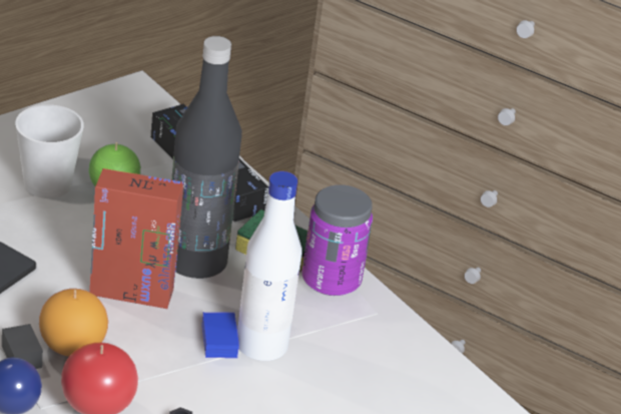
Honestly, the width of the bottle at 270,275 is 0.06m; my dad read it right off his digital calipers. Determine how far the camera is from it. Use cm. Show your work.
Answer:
Real size: about 6.0 cm (as stated)
Edges: (245, 262), (299, 269)
Size in pixels = sqrt((299 - 245)^2 + (269 - 262)^2) = 54 px
Focal length: about 2070 px
Distance = focal length * real size / size in pixels = 2070 * 6.0 / 54 = 230.0 cm
